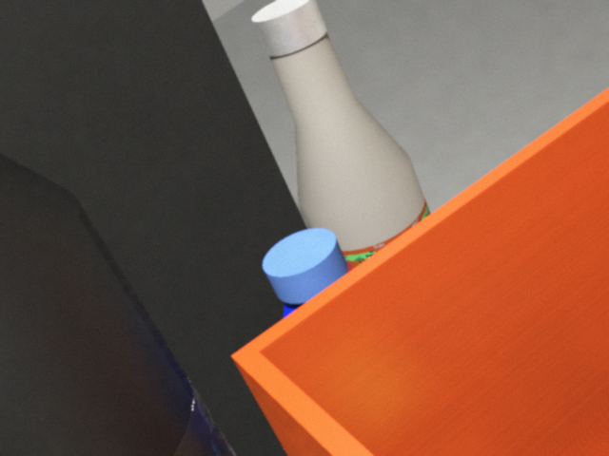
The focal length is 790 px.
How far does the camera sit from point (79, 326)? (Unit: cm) About 22 centimetres.
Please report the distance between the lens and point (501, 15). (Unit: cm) About 332.4 centimetres.
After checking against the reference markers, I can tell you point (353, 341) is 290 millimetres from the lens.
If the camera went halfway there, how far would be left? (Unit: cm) 14.5 centimetres.
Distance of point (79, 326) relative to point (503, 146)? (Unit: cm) About 248 centimetres.
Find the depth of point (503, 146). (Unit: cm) About 259.3 centimetres.
